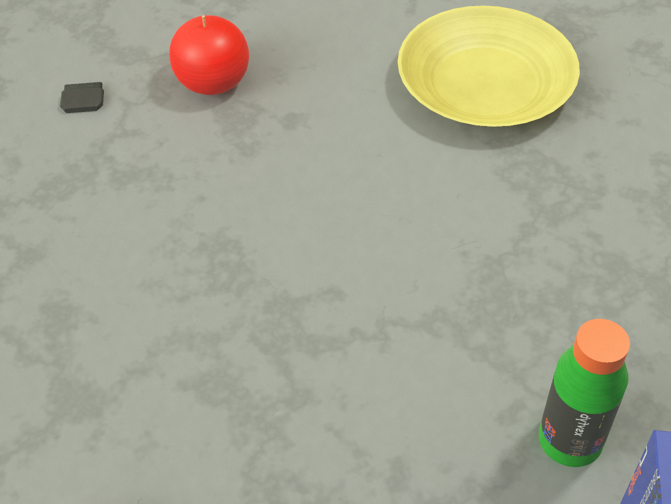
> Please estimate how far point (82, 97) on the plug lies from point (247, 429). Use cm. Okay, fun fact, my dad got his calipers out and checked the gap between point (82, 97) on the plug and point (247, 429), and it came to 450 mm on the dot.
45 centimeters.
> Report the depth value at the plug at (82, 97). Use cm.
Approximately 111.2 centimeters.
